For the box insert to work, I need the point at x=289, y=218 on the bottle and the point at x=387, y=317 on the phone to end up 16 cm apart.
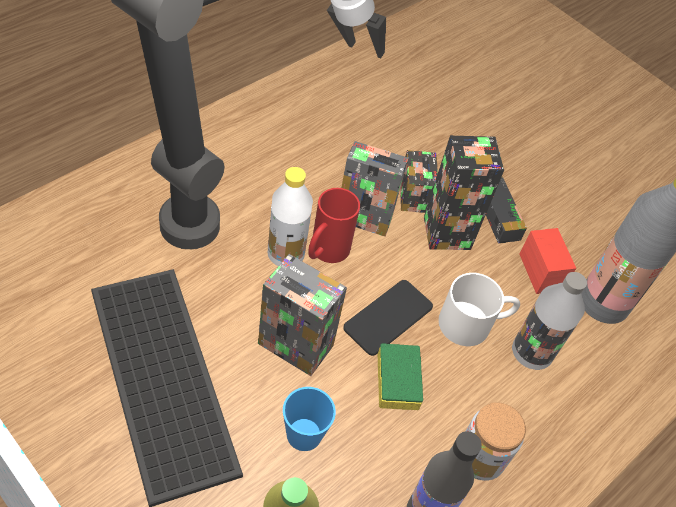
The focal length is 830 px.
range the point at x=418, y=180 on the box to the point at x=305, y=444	50.2 cm
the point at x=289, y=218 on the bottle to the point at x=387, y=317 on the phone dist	22.5 cm
